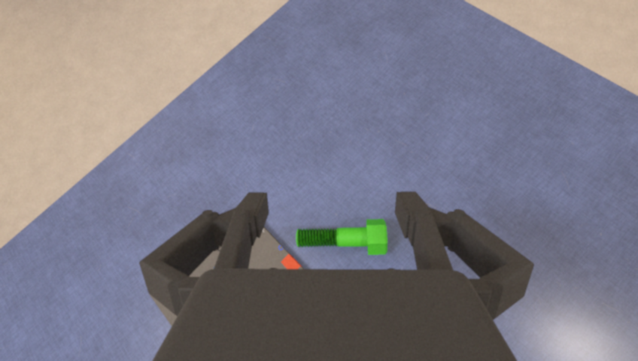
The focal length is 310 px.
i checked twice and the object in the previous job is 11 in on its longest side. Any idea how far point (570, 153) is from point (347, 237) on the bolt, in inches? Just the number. 10
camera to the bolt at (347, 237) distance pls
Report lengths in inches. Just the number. 12
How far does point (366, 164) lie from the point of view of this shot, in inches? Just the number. 14
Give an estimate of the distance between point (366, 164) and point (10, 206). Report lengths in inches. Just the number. 71
